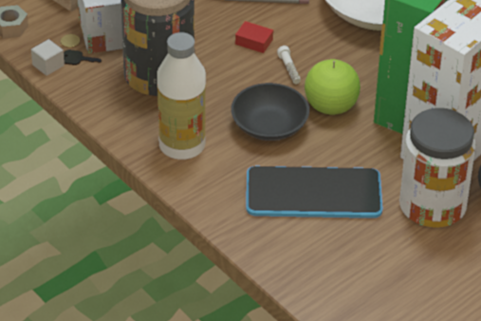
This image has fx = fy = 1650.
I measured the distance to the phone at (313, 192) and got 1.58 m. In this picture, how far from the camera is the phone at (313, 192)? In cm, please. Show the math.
Depth ≈ 158.0 cm (from the question)
So the depth is 158.0 cm.
